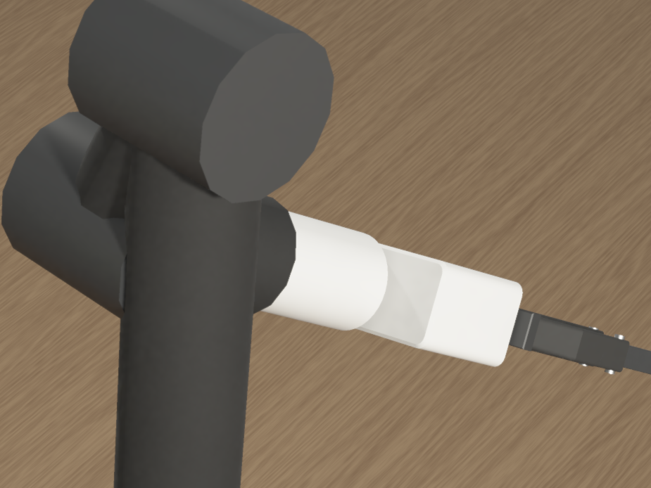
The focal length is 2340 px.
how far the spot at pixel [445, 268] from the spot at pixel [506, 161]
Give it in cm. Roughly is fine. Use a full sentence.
The straight-line distance between the spot at pixel [445, 268] and the spot at pixel [506, 161] is 194 centimeters.

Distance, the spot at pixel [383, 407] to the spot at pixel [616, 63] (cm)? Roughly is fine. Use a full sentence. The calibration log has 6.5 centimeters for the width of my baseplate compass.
As the crow flies, the spot at pixel [383, 407] to the spot at pixel [616, 63] is 71 centimeters.

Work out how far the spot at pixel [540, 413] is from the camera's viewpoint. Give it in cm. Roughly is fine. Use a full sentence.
The camera is separated from the spot at pixel [540, 413] by 252 centimeters.

